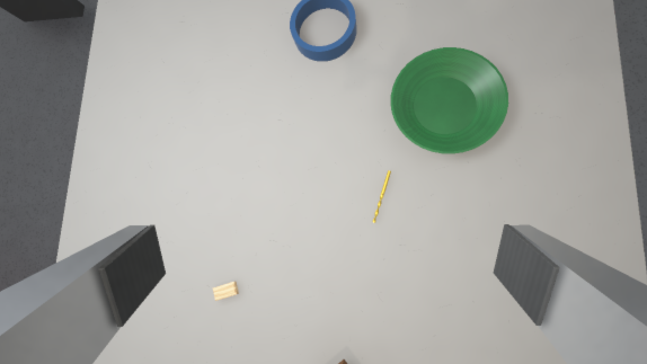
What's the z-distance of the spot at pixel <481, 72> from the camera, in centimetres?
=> 38
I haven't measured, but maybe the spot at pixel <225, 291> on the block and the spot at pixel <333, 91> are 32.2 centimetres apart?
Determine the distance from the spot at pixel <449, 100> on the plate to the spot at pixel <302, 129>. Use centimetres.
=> 19.7
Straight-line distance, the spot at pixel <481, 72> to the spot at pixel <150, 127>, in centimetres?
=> 47.2
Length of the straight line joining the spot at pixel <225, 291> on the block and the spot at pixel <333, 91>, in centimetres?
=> 30.4
